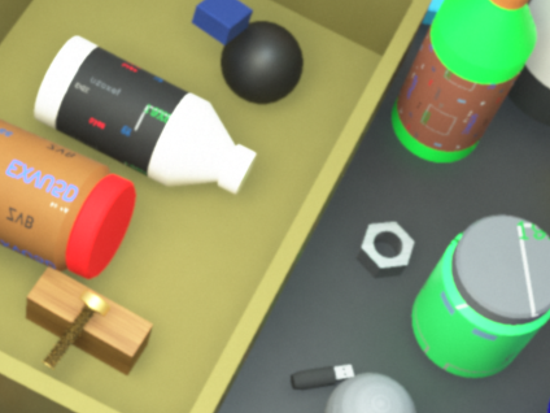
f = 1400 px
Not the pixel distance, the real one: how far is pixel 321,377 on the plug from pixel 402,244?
4.4 inches.
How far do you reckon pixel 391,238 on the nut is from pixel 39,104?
9.7 inches.
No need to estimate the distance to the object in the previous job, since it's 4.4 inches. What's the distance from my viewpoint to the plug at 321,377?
34.5 inches.
